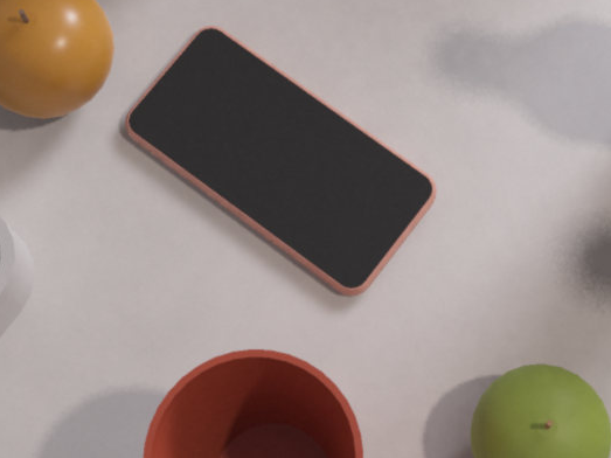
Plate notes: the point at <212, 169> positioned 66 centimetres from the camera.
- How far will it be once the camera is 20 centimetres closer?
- 46 centimetres
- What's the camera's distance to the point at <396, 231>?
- 64.7 centimetres
